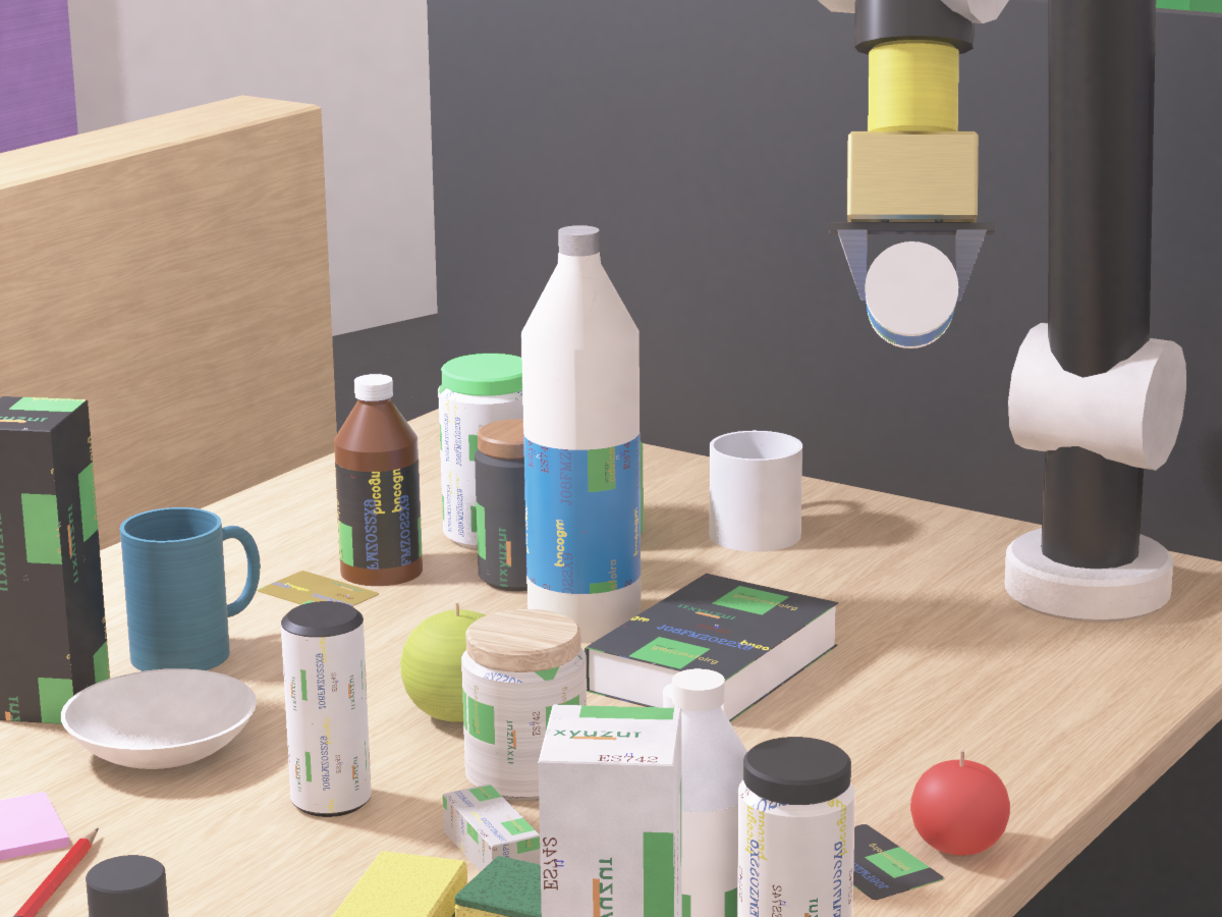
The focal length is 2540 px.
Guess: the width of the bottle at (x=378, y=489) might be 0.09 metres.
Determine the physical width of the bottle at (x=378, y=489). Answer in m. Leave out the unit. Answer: 0.07
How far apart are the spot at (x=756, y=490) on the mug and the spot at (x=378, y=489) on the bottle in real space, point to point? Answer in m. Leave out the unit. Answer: 0.31
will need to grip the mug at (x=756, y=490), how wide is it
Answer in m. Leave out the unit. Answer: 0.08
